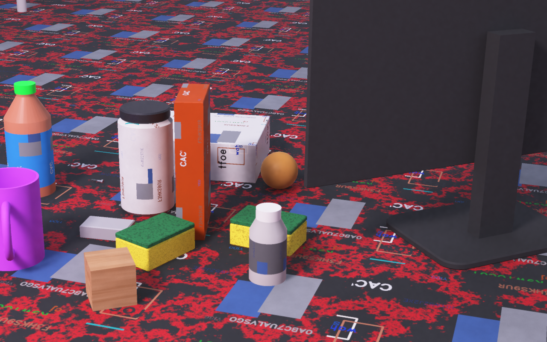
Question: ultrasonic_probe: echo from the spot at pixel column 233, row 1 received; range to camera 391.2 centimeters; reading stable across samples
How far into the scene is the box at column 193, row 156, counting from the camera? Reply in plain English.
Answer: The distance between the lens and the box at column 193, row 156 is 151.9 centimeters.

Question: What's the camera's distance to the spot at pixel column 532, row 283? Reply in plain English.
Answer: The camera sees the spot at pixel column 532, row 283 at a depth of 144 centimeters.

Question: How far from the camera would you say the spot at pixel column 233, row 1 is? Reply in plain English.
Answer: Measured from the camera, the spot at pixel column 233, row 1 is 391.2 centimeters away.

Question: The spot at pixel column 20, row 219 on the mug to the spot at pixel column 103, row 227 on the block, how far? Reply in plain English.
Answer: Going straight from the spot at pixel column 20, row 219 on the mug to the spot at pixel column 103, row 227 on the block covers 17 centimeters.

